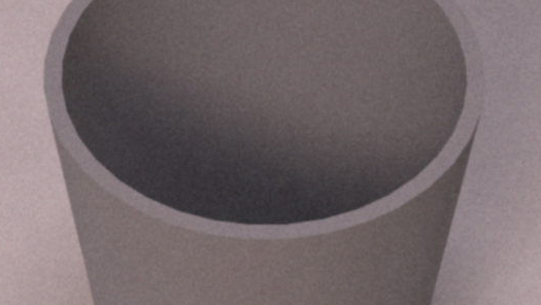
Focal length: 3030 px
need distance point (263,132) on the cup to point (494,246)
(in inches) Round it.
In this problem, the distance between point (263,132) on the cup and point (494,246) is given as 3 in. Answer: 3 in
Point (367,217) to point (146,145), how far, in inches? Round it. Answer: about 3 in
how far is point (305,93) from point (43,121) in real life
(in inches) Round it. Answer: about 4 in
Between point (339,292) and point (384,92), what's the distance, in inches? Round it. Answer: about 2 in
